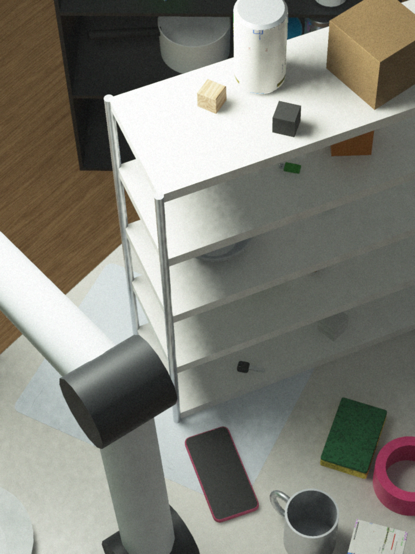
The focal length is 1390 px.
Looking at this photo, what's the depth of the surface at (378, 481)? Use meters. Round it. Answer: 2
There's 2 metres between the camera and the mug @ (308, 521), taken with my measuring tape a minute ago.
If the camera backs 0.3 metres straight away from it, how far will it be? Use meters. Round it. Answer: 2.3
